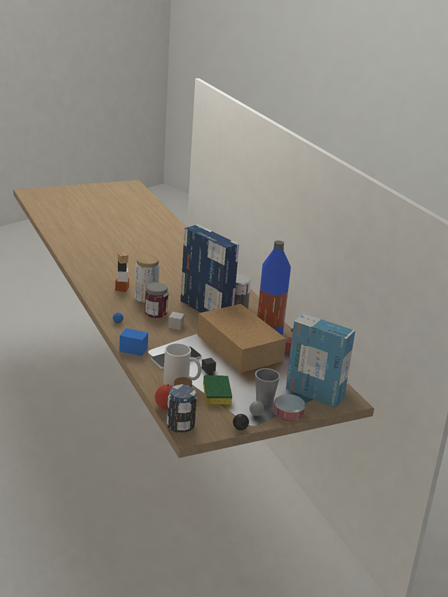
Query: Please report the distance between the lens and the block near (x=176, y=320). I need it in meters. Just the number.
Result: 2.64
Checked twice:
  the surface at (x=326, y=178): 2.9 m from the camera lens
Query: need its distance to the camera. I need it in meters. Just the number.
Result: 2.9
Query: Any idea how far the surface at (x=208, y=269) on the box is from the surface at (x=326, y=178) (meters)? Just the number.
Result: 0.57
